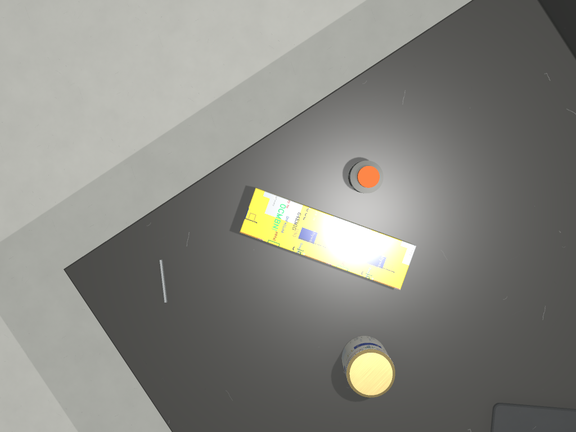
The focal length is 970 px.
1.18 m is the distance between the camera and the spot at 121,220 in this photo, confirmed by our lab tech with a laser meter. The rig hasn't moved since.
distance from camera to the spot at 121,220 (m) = 1.18
